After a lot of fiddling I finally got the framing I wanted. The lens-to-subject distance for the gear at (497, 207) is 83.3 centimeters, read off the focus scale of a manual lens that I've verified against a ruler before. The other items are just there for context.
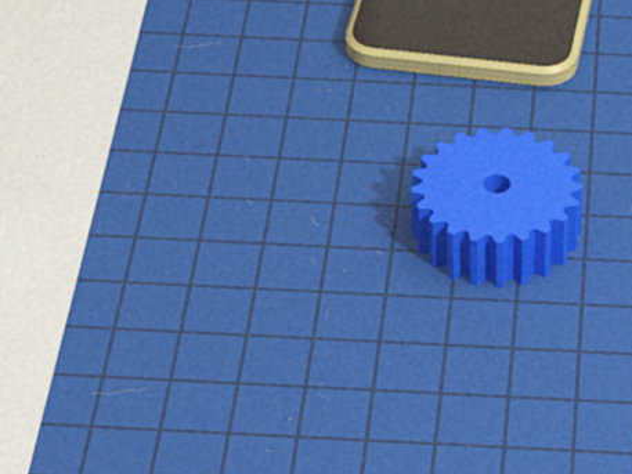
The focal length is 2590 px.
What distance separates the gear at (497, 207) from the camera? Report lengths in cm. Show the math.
Depth: about 83.3 cm (as stated)
There's nothing to calculate: the depth is 83.3 cm.
